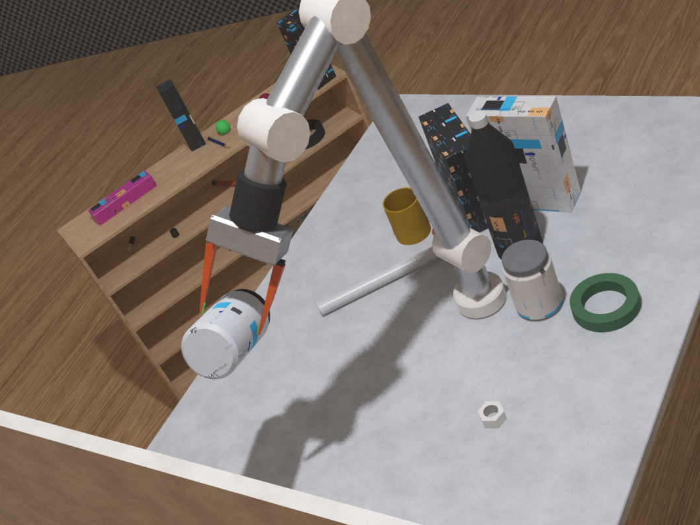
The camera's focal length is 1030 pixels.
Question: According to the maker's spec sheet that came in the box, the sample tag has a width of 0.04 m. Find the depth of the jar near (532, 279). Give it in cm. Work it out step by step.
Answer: Actual size ≈ 8.2 cm
Edges: (508, 287), (555, 271)
Size in pixels = √((555 − 508)² + (287 − 271)²) = 50 px
Distance = focal length × actual size ÷ size in pixels = 1030 × 8.2 ÷ 50 = 168.9 cm
